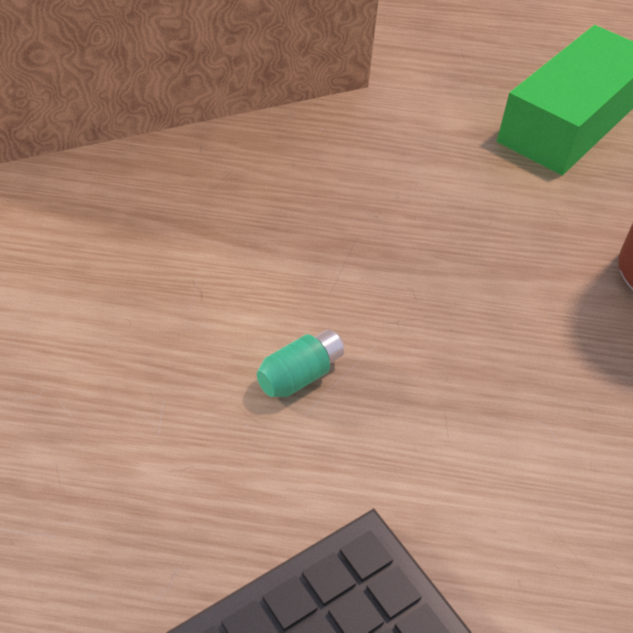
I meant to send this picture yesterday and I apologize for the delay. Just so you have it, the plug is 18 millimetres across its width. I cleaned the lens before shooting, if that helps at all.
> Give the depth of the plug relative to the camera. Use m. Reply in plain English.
Depth: 0.363 m.
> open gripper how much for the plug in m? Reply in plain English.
That's given as 0.018 m.
